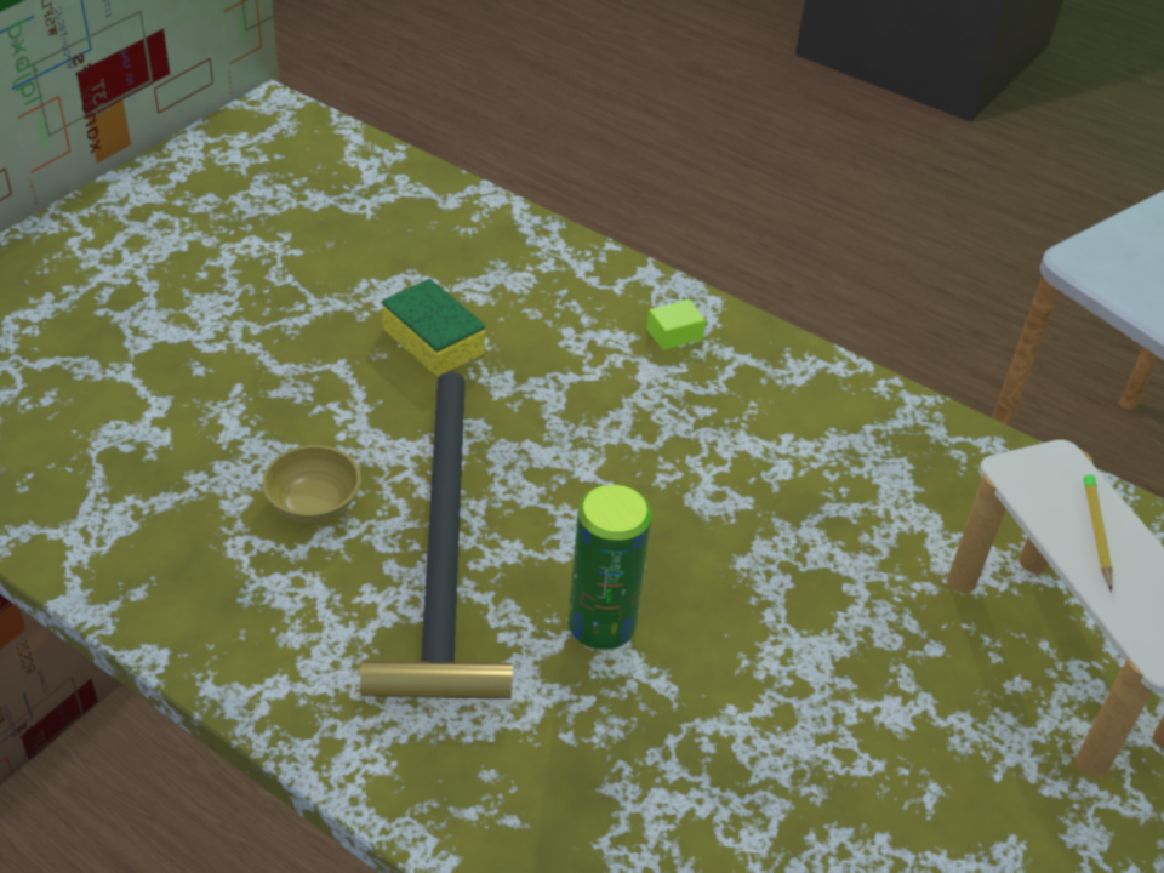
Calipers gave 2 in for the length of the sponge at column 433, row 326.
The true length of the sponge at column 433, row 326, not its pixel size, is 2 in.
